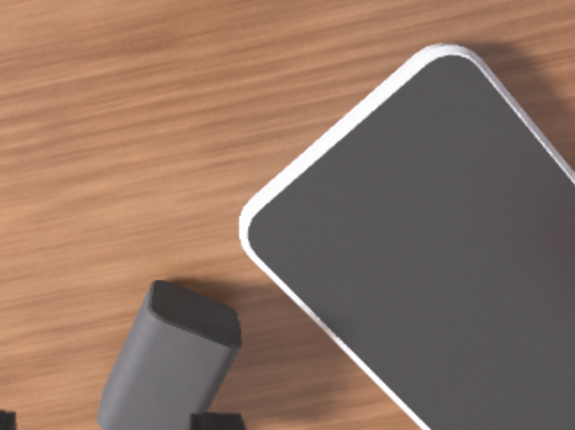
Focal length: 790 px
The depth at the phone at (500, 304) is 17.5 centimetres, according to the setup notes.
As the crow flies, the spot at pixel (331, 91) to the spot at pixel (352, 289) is 4.2 centimetres.
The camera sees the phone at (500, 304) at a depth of 17.5 centimetres.
